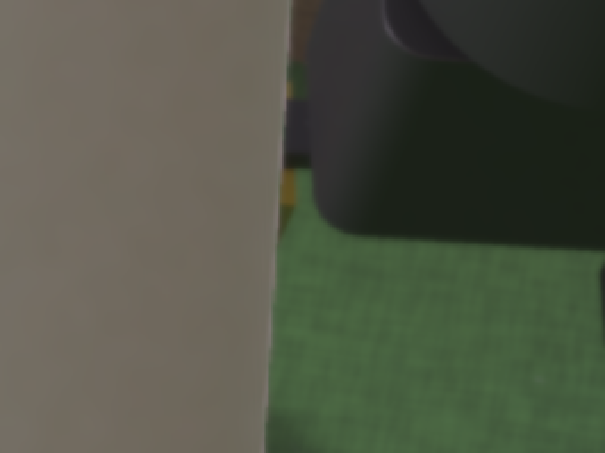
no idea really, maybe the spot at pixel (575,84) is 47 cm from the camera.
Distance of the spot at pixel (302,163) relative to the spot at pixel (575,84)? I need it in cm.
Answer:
8
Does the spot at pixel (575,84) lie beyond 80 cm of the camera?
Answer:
No.
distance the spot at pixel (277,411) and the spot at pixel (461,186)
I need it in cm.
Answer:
18
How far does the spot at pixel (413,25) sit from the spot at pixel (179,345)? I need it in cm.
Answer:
27
